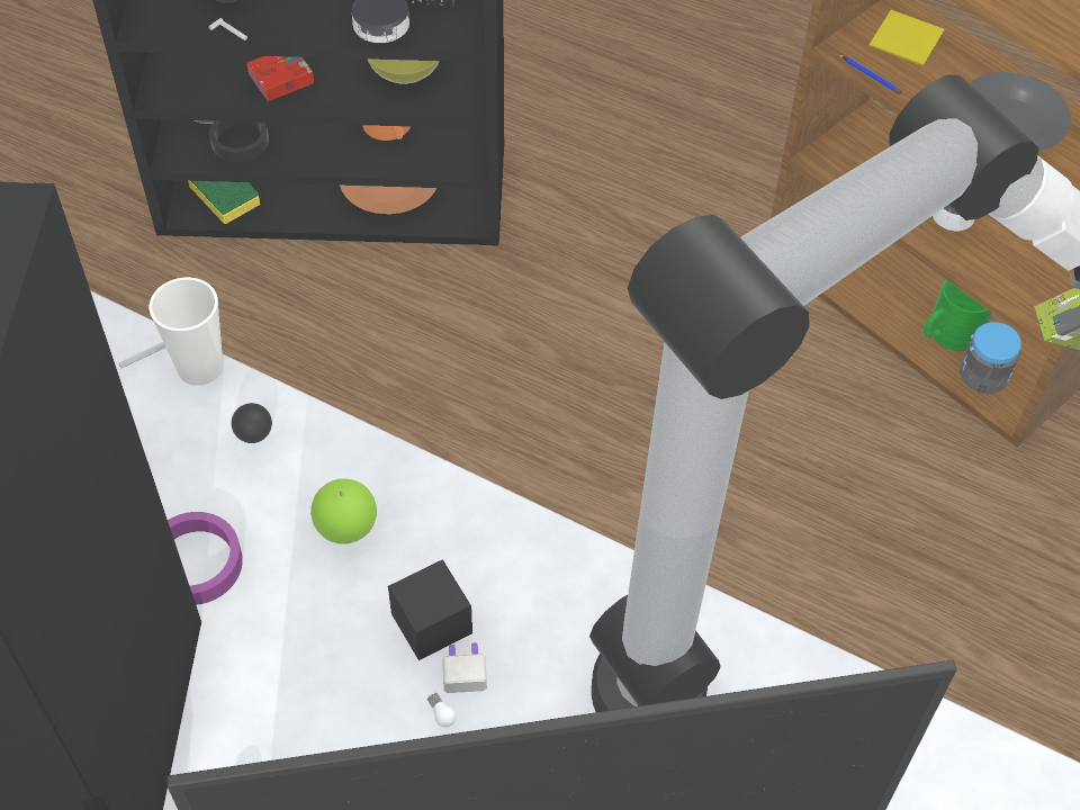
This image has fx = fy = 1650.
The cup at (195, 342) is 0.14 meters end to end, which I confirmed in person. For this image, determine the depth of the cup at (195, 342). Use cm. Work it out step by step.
Real size = 14.0 cm (your figure)
Endpoints: (181, 278), (190, 384)
Apparent size = √((190 − 181)² + (384 − 278)²) = 106 px
Distance from the camera = focal length × real size / apparent size = 1650 × 14.0 / 106 = 217.9 cm
